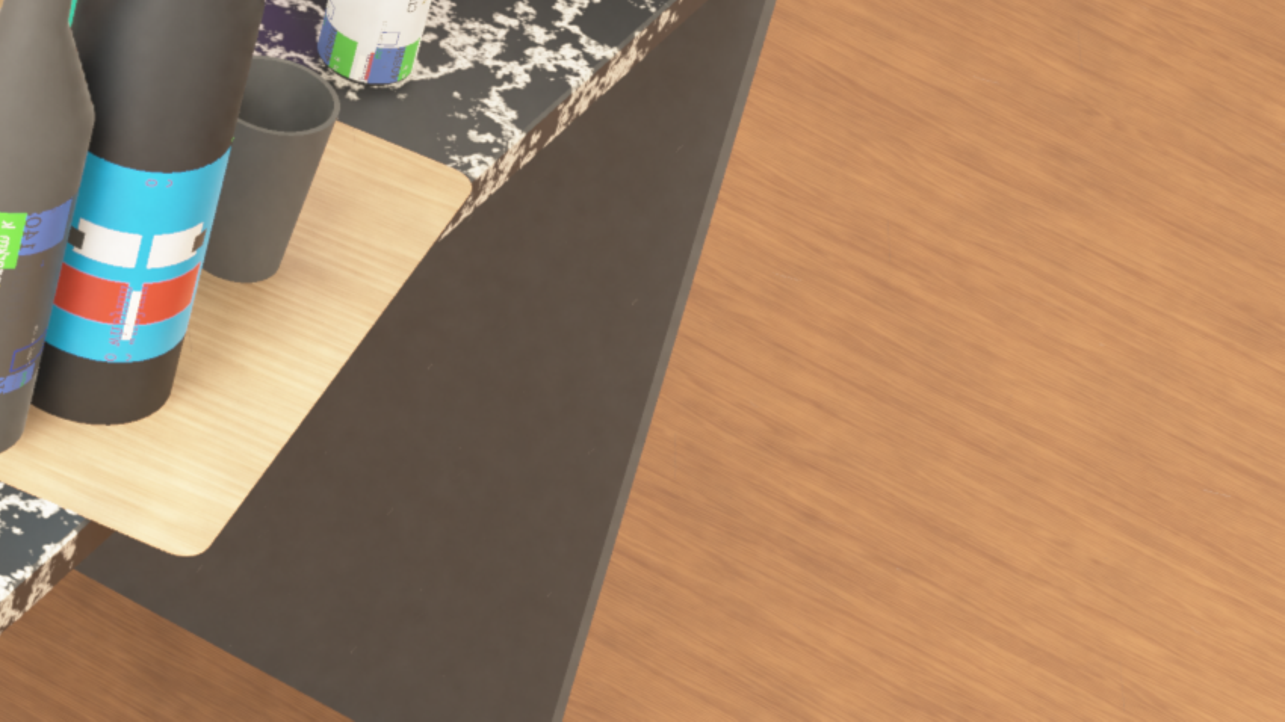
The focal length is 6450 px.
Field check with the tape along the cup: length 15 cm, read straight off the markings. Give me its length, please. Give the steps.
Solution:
Actual size = 15.0 cm (as stated)
No estimate is needed, so the answer is 15.0 cm.
